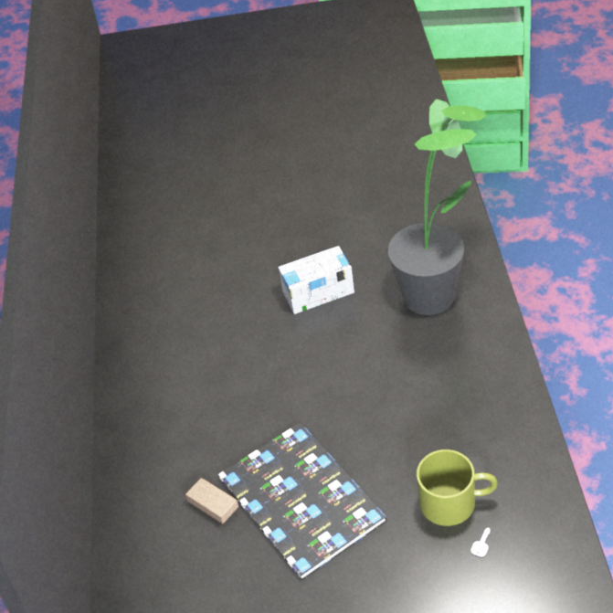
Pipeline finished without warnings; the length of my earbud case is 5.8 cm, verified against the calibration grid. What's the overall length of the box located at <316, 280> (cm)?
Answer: 13 cm
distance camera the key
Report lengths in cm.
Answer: 192 cm
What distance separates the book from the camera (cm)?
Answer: 200 cm
